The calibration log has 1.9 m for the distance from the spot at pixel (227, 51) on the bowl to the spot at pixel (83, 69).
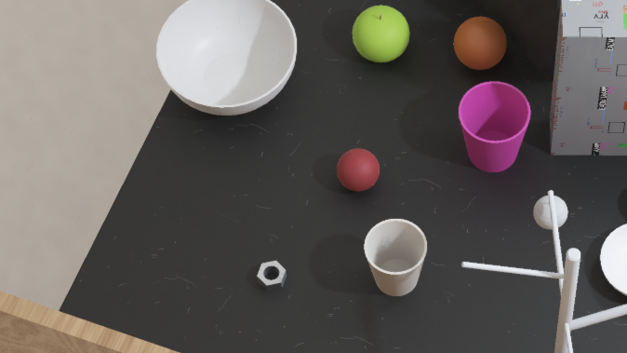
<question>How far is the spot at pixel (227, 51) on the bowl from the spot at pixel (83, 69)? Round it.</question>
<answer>1.9 m.</answer>
